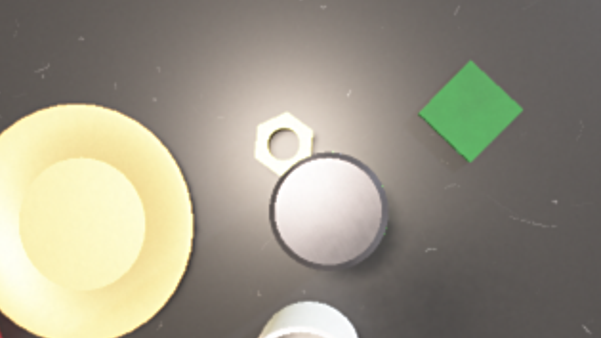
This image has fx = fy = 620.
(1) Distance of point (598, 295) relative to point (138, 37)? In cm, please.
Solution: around 38.6 cm
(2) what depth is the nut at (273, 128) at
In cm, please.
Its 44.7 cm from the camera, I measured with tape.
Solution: 44.7 cm
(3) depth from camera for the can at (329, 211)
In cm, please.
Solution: around 34 cm
